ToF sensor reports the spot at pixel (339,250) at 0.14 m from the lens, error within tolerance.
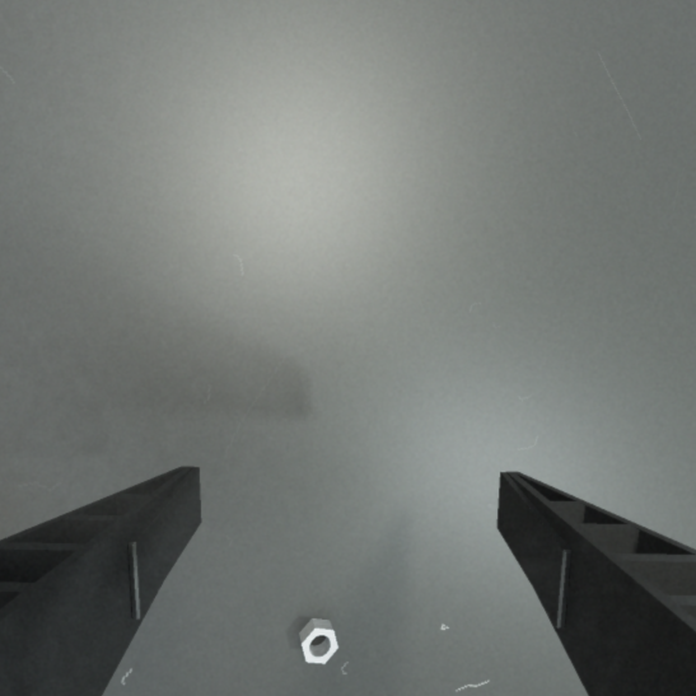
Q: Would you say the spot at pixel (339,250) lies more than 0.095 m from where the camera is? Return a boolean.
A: true
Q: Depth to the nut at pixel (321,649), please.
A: around 0.138 m
